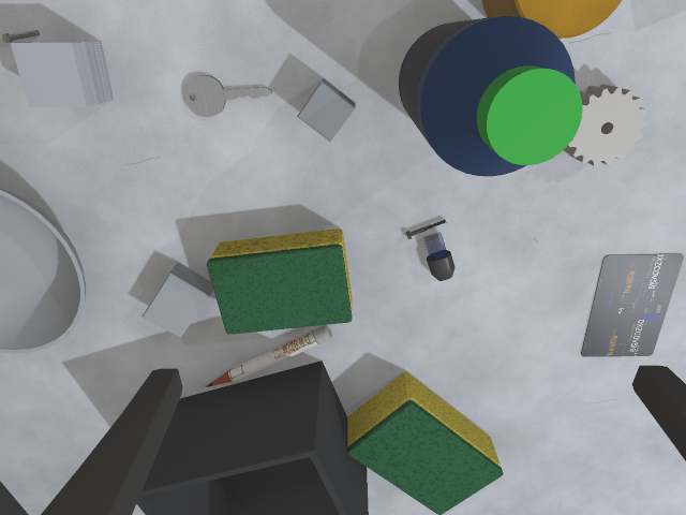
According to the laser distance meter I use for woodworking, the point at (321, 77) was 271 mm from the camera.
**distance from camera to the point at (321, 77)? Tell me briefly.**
271 mm.

